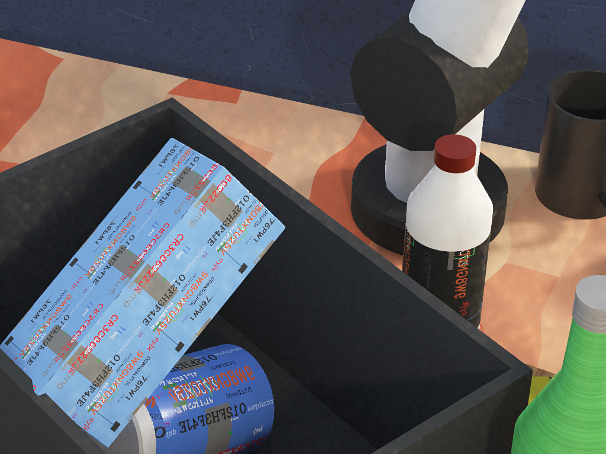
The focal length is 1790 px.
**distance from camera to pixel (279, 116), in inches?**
Around 64.1in.

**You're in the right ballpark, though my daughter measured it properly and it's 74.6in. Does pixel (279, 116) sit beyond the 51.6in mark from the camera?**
Yes

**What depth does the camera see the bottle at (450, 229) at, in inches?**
59.7in.

